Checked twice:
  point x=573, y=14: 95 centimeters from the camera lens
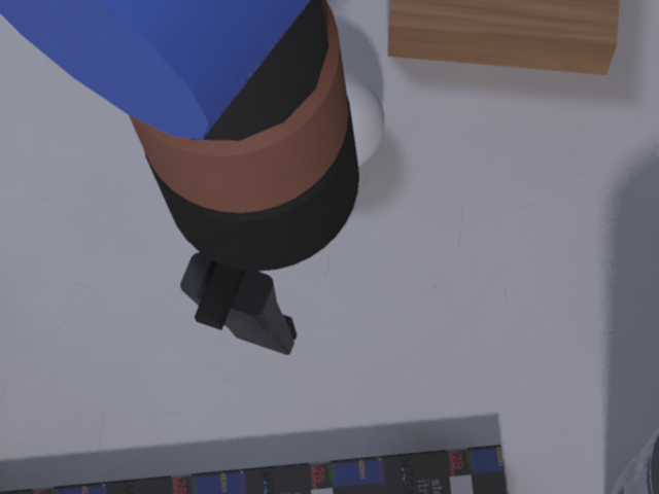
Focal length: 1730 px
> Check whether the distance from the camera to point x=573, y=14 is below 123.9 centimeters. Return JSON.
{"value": true}
